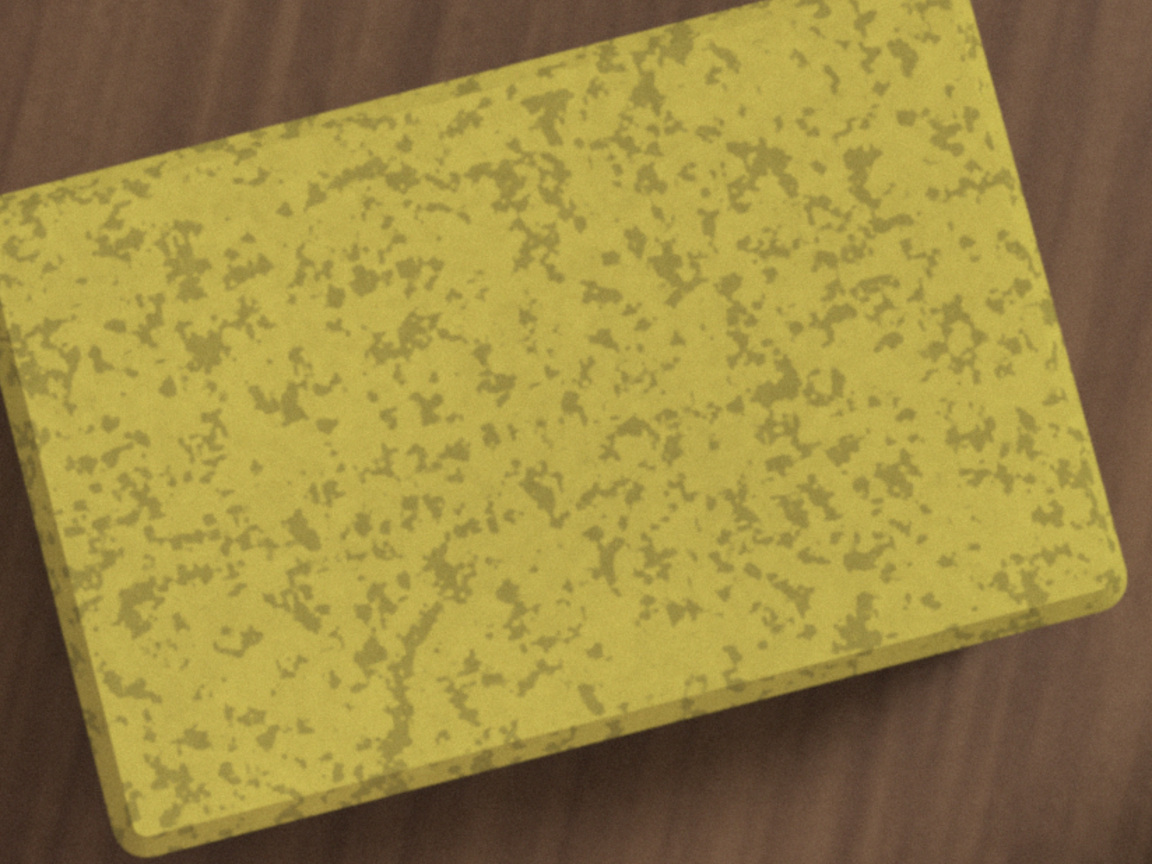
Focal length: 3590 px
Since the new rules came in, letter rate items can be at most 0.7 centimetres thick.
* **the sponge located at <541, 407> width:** 6.2 centimetres
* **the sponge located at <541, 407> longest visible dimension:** 9.6 centimetres
